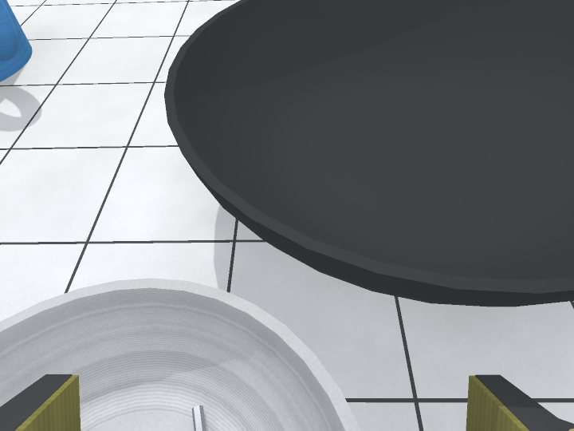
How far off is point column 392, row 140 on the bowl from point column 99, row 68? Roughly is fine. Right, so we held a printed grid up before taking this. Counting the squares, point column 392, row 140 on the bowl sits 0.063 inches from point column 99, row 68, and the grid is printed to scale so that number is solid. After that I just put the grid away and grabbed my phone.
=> 0.063 inches can't be right. It looks like about 7 inches.
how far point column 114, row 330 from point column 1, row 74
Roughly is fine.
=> about 8 inches
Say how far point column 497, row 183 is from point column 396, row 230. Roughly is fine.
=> about 2 inches
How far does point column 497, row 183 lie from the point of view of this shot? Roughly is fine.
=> about 6 inches
